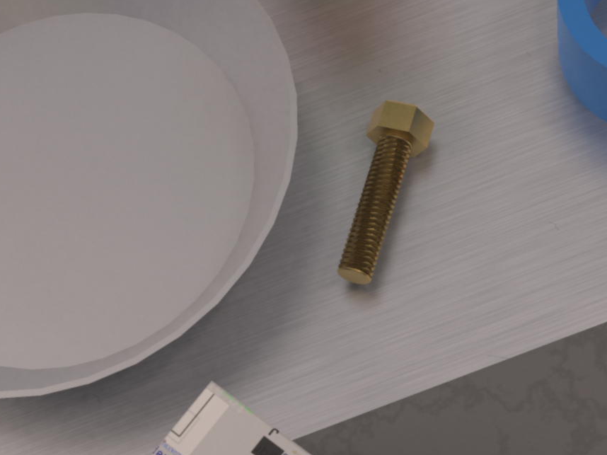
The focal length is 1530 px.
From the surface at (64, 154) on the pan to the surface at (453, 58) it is 18.9 cm.
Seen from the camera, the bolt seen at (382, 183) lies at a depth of 67.4 cm.
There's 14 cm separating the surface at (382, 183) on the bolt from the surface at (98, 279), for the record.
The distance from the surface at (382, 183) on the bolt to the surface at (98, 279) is 14 cm.
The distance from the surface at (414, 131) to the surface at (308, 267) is 7.9 cm.
